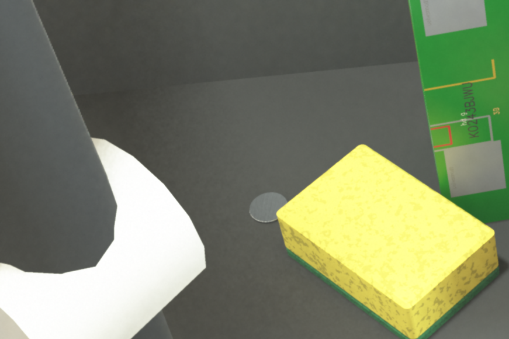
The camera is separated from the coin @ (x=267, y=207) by 934 mm.
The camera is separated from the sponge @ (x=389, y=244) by 860 mm.
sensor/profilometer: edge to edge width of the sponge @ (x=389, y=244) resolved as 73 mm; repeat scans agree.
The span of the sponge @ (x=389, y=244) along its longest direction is 106 mm.
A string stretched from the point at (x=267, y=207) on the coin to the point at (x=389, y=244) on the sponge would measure 103 mm.
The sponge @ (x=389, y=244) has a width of 73 mm.
